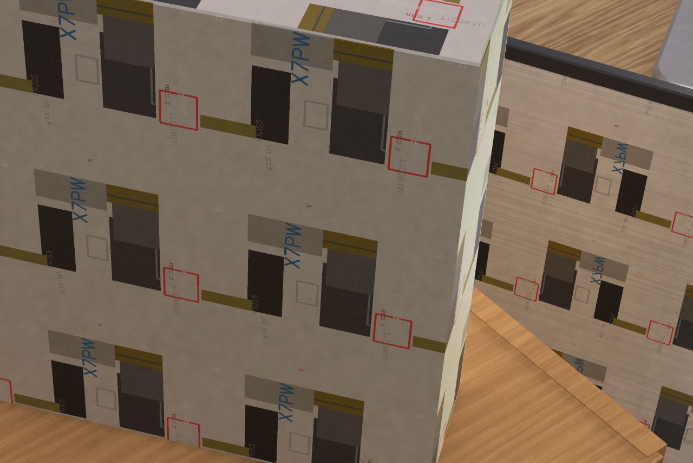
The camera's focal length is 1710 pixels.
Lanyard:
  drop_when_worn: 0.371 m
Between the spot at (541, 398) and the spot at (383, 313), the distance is 0.128 m.
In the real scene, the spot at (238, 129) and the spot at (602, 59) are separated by 2.594 m, point to point.
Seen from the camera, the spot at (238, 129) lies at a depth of 0.561 m.
